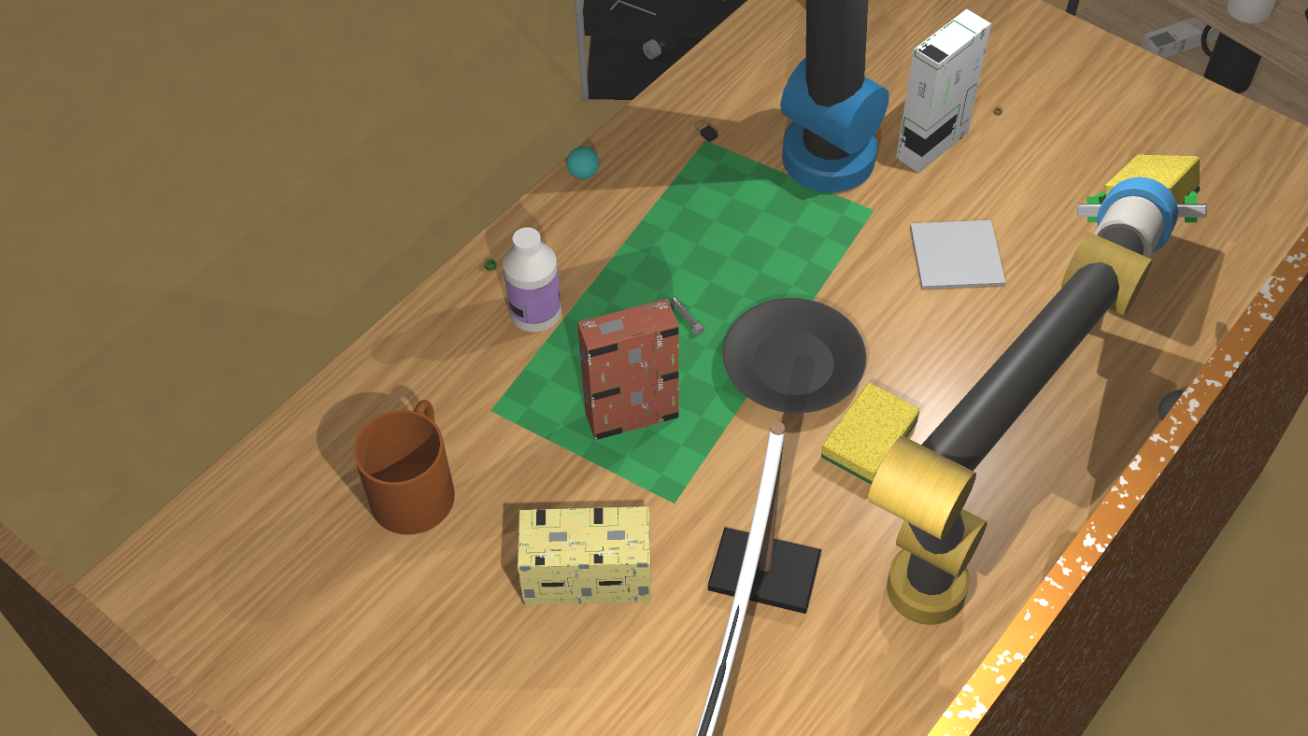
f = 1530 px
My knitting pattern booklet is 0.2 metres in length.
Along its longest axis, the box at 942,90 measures 0.19 metres.
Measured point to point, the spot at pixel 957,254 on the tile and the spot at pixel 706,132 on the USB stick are 0.35 metres apart.
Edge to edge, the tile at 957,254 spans 0.1 metres.
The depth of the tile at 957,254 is 1.79 metres.
